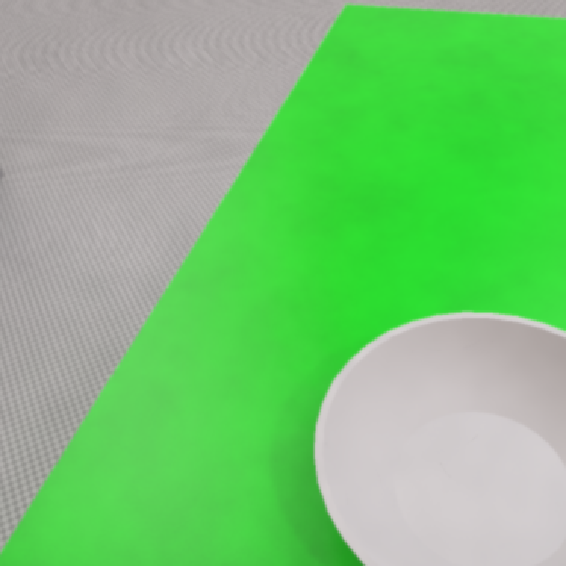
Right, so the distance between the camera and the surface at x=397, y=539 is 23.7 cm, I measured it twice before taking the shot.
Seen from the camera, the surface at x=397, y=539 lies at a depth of 23.7 cm.
